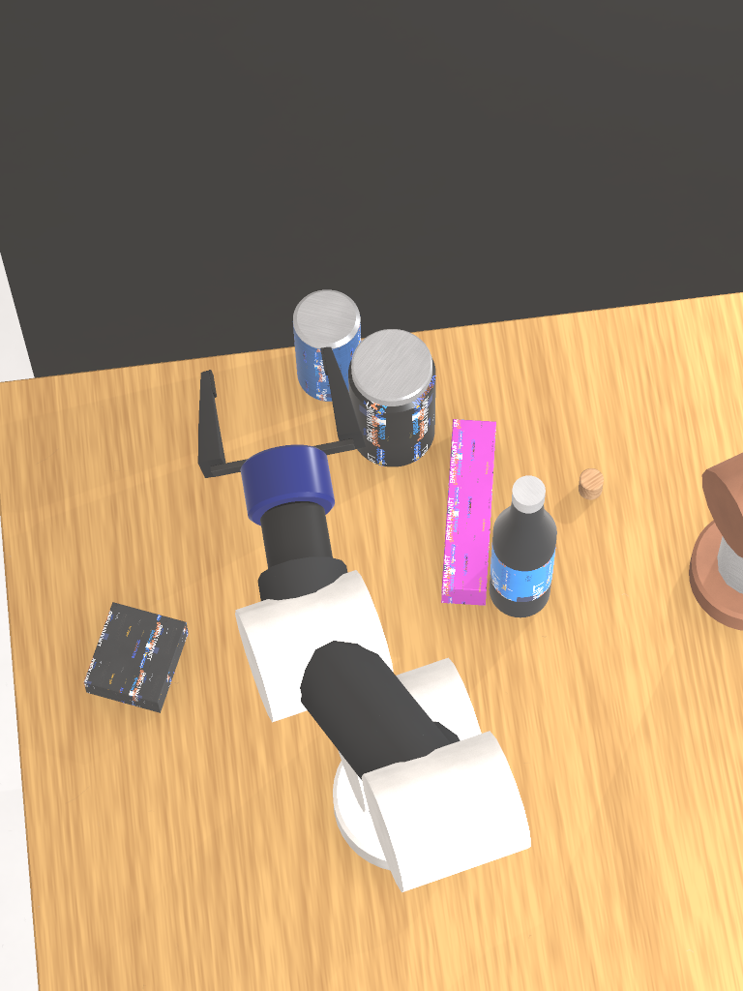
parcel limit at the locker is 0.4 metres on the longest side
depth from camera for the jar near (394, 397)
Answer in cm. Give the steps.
Actual span ≈ 8.1 cm
Endpoints: (350, 398), (434, 398)
Span in the image = 434 - 350 = 84 px
Focal length ≈ 2750 px
Distance = focal length × actual span / span in the image = 2750 × 8.1 / 84 = 265.2 cm
